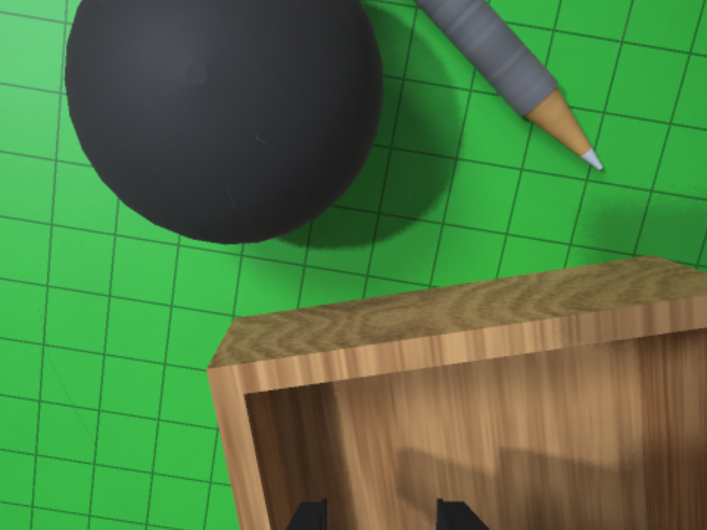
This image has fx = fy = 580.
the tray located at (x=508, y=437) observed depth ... 15 centimeters.
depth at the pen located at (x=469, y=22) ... 12 centimeters.
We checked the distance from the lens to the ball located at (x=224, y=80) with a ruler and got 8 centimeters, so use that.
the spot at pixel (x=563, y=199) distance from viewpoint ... 14 centimeters.
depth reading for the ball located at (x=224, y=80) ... 8 centimeters.
